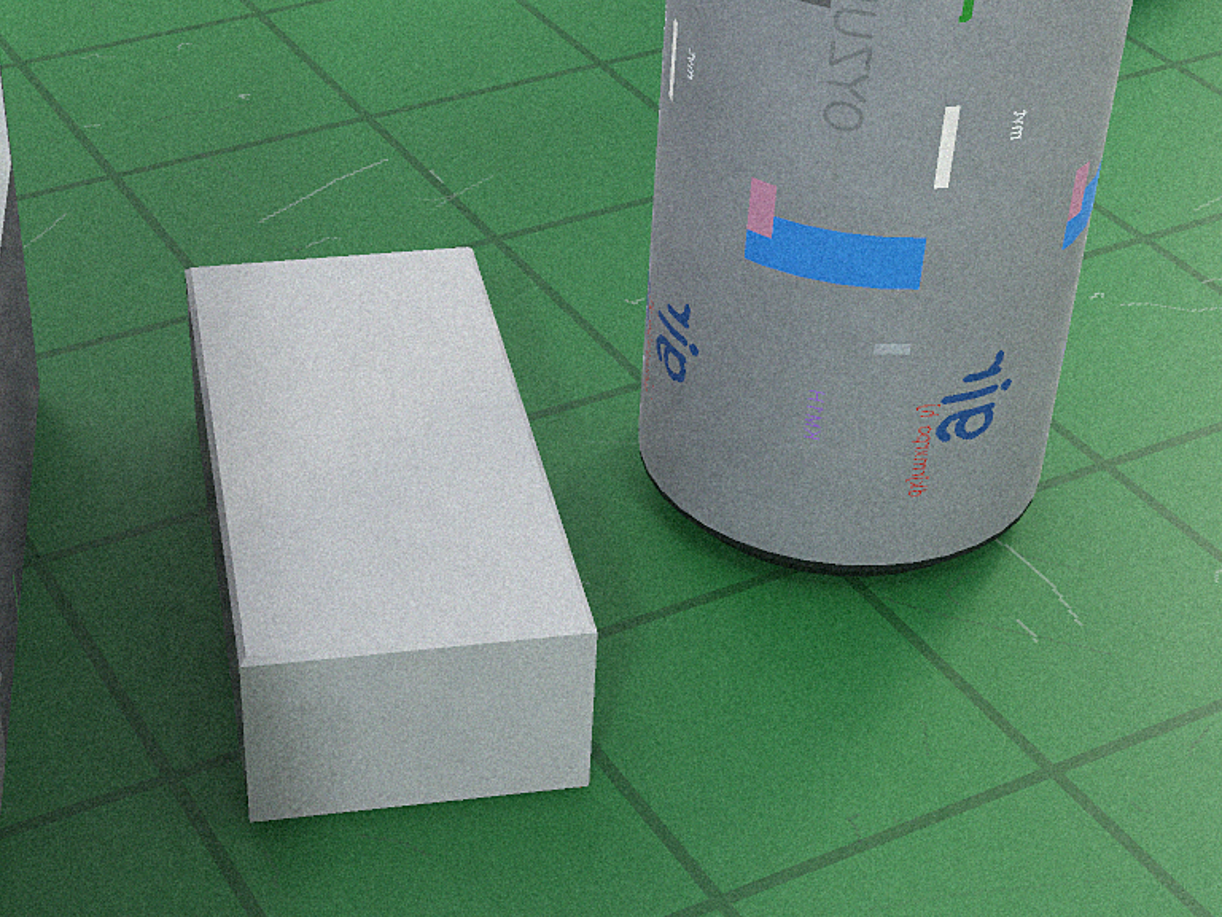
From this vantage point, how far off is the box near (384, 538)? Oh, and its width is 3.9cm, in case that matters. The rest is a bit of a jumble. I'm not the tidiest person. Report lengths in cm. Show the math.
True size = 3.9 cm (as stated)
Edges: (213, 550), (554, 505)
Apparent size = √((554 - 213)² + (550 - 505)²) = 344 px
Focal length ≈ 2370 px
Distance from the camera = focal length × true size / apparent size = 2370 × 3.9 / 344 = 26.9 cm
